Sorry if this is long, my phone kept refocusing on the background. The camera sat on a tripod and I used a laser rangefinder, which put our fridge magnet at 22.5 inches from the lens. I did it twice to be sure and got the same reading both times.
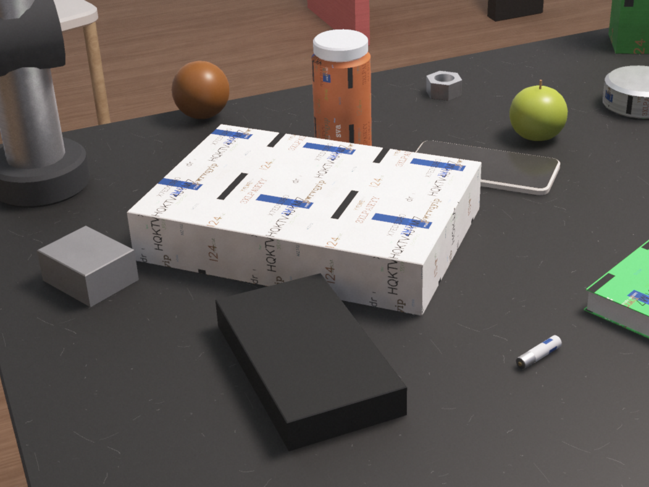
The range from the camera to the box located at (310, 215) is 38.3 inches.
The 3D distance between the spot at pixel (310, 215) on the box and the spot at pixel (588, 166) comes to 13.5 inches.
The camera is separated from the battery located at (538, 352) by 33.9 inches.
